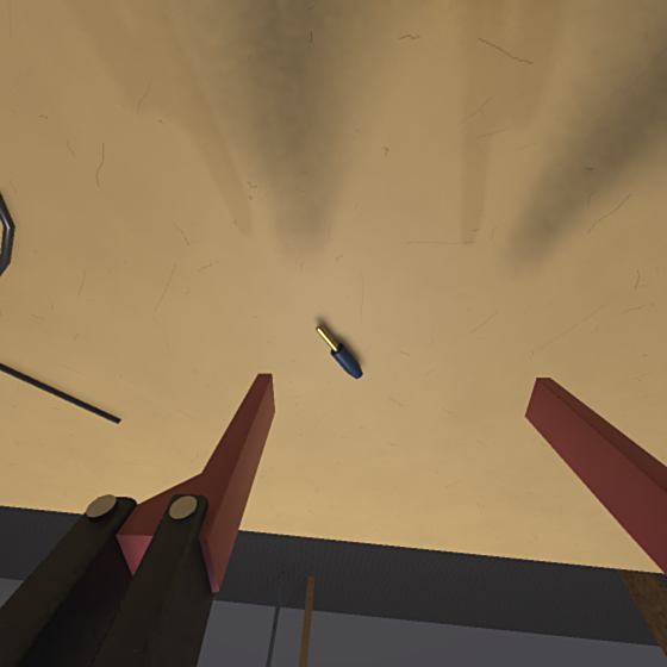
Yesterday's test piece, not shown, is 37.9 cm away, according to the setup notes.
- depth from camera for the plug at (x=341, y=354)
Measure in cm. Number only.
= 16.8
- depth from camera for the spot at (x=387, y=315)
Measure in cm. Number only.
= 16.2
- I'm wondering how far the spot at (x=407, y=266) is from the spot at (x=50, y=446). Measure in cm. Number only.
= 31.8
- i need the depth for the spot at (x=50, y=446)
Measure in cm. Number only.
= 25.4
